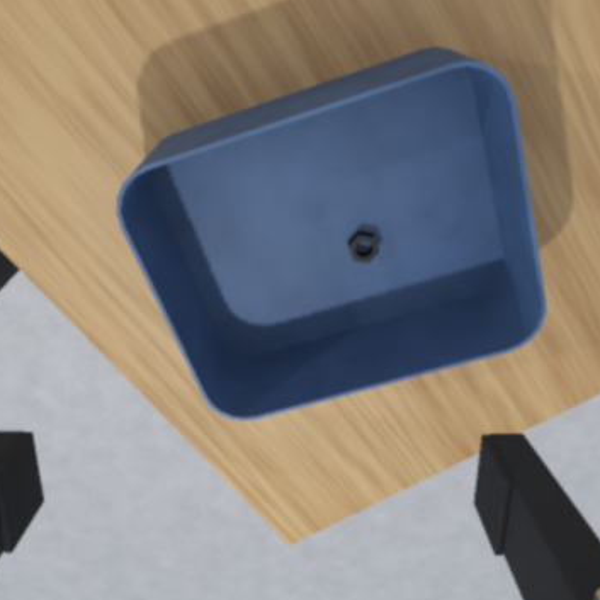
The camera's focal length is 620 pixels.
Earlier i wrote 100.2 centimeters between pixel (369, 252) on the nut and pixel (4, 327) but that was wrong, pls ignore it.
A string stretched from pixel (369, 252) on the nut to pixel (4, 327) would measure 135.1 centimeters.
